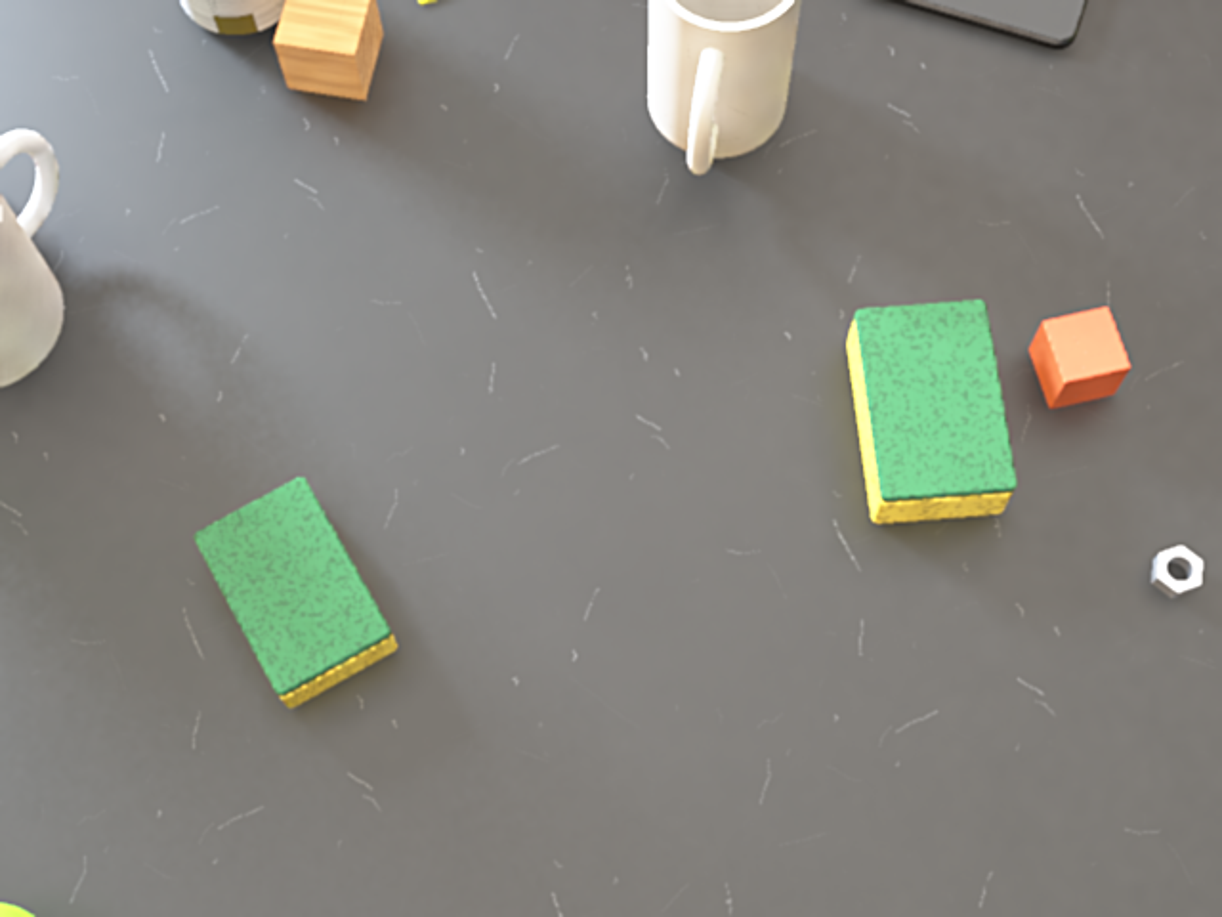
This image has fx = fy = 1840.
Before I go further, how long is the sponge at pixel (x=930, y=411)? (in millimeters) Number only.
98

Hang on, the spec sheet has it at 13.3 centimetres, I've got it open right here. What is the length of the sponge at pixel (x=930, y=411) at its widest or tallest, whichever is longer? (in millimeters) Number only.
133

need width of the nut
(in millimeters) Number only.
28

